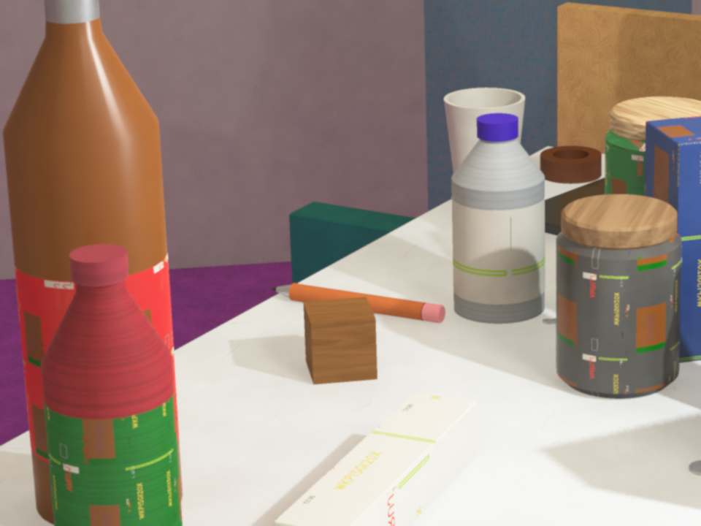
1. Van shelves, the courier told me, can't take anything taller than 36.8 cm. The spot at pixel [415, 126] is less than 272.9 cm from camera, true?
No
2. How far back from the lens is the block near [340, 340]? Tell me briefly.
About 142.2 cm.
